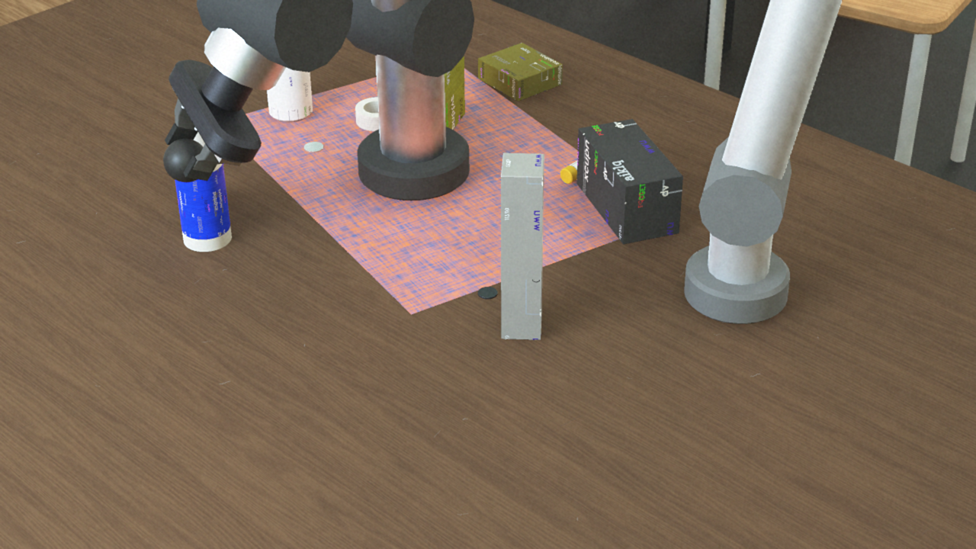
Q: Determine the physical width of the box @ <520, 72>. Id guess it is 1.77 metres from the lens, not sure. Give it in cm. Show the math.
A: Distance ≈ 195.9 cm
Opposite edges: (486, 83), (553, 59)
Apparent size = √((553 − 486)² + (83 − 59)²) = 71 px
Focal length ≈ 1560 px
Real size = distance × apparent size / focal length = 195.9 × 71 / 1560 = 8.9 cm
